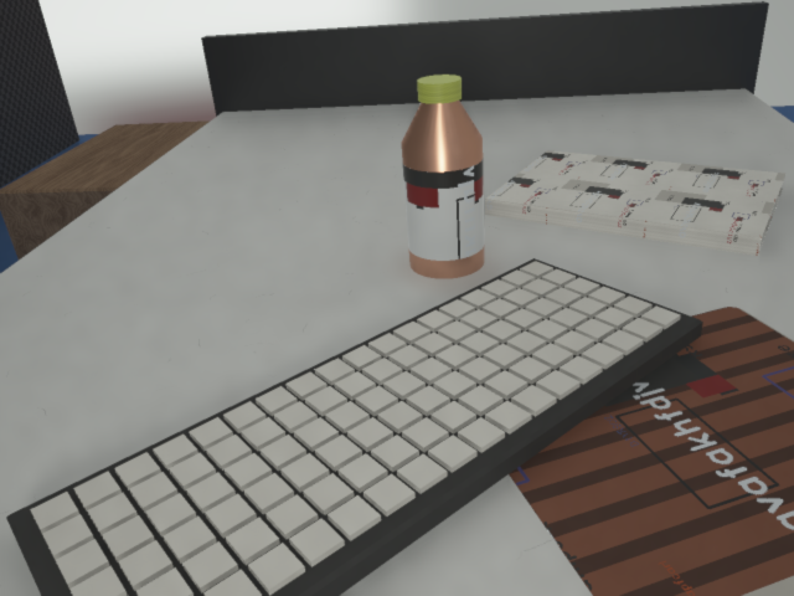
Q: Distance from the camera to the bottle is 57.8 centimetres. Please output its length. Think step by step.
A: Depth = 57.8 cm (your figure)
Edge pixels: (438, 75), (447, 278)
Span in pixels = √((447 − 438)² + (278 − 75)²) = 203 px
Focal length ≈ 700 px
Actual span = depth × span in pixels / focal length = 57.8 × 203 / 700 = 16.8 cm
